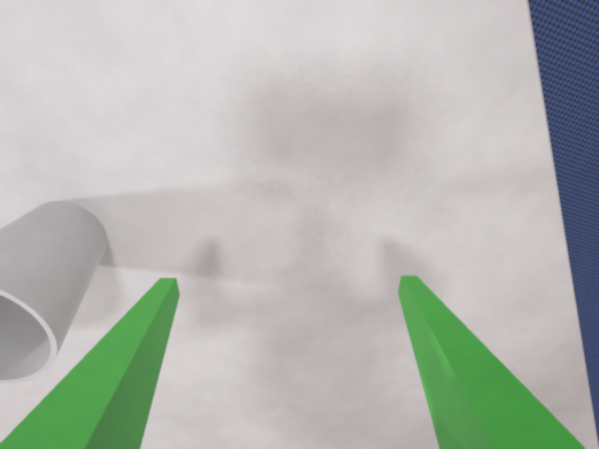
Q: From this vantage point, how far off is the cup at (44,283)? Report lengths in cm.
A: 19.3 centimetres
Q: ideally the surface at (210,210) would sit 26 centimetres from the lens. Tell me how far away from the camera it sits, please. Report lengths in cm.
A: 26.2 centimetres
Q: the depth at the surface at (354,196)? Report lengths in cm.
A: 26.1 centimetres
